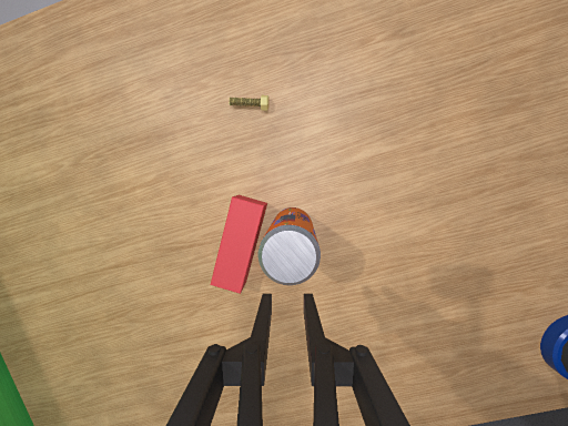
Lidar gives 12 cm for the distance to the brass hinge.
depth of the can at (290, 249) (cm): 21
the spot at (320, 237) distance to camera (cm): 34
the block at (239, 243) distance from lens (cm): 31
